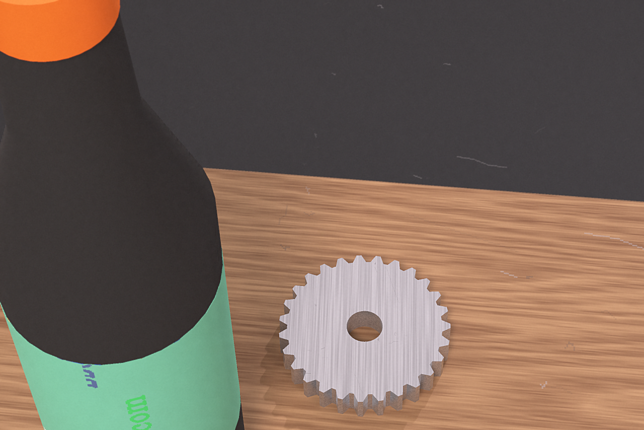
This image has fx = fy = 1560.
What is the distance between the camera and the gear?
The camera is 516 millimetres from the gear.

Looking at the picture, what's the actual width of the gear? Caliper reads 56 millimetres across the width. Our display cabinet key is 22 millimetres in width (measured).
It's 56 millimetres, as stated.

